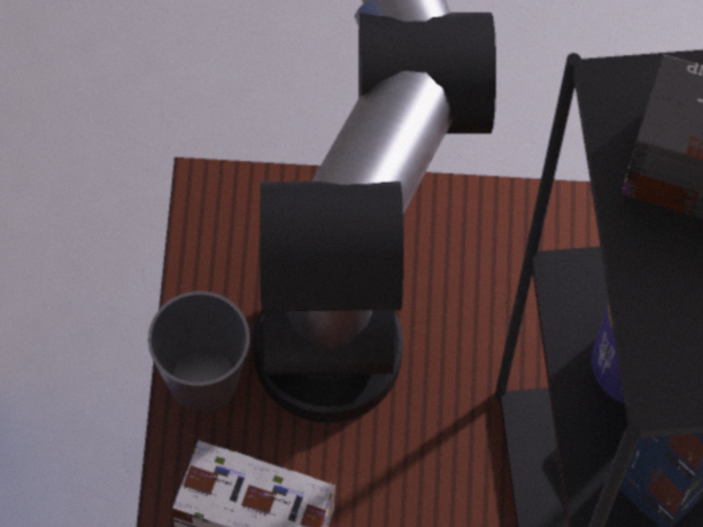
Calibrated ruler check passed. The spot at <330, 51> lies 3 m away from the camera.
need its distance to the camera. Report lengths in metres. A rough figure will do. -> 3 m
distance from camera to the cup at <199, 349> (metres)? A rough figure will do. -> 2 m
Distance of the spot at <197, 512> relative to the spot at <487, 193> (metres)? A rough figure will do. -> 0.4 m
